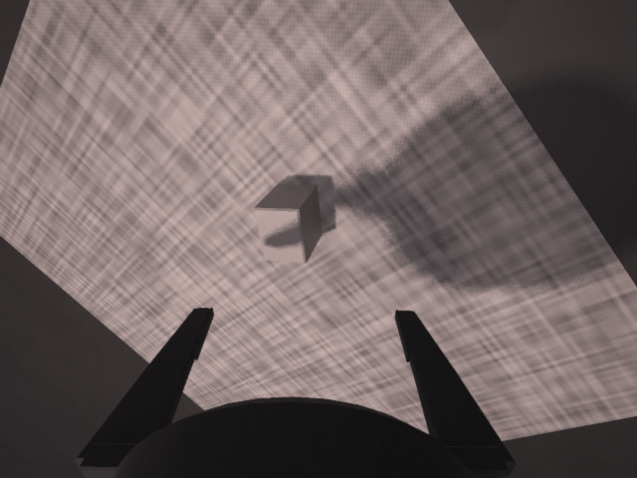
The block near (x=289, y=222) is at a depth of 16cm.
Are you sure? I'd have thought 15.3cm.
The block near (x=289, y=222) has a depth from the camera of 16cm.
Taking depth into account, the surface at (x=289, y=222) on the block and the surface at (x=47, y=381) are 40.6cm apart.
